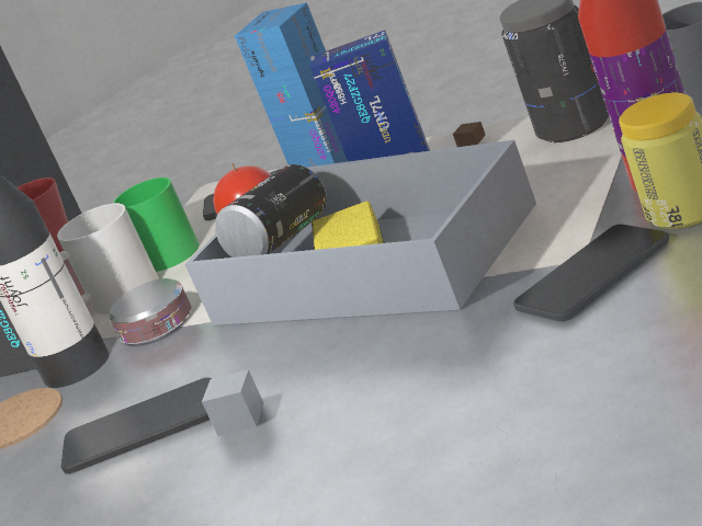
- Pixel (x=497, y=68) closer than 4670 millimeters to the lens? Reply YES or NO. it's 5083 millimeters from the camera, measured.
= NO
